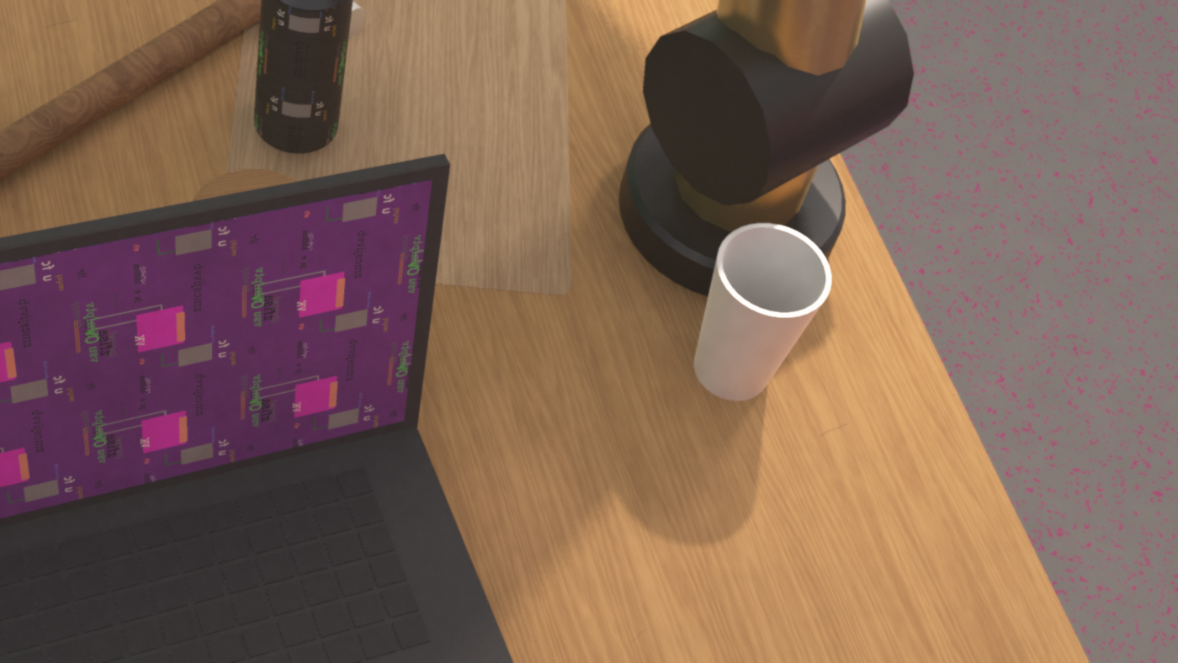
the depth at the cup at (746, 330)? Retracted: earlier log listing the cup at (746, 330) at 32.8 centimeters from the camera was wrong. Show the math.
True size ≈ 11.0 cm
Edge pixels: (699, 379), (799, 233)
Size in the image = sqrt((799 - 699)^2 + (379 - 233)^2) = 177 px
Focal length ≈ 1890 px
Depth = focal length * true size / size in the image = 1890 * 11.0 / 177 = 117.5 cm
